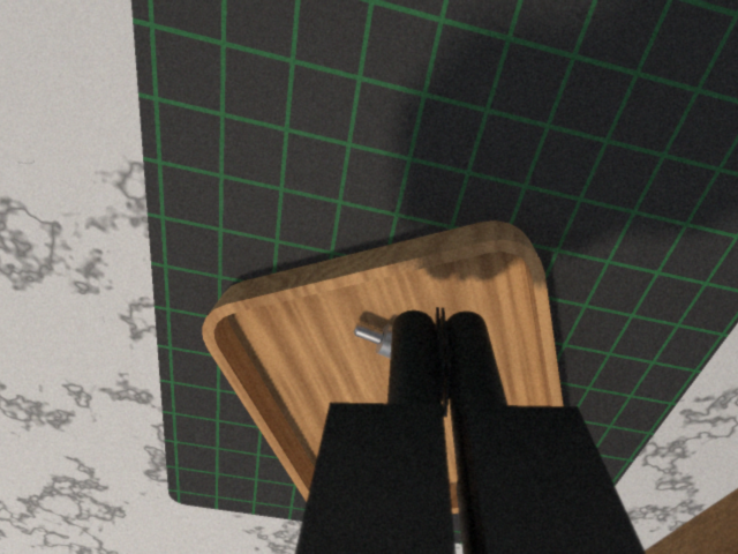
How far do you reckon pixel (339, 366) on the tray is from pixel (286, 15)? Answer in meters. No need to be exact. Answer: 0.13
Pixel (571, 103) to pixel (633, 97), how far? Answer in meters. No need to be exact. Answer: 0.02
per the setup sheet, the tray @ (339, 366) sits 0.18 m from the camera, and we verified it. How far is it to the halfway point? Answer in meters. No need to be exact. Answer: 0.09
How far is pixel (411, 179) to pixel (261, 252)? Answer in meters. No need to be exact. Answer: 0.06
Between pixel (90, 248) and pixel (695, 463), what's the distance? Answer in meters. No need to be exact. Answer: 0.28
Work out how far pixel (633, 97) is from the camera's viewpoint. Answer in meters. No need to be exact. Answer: 0.12
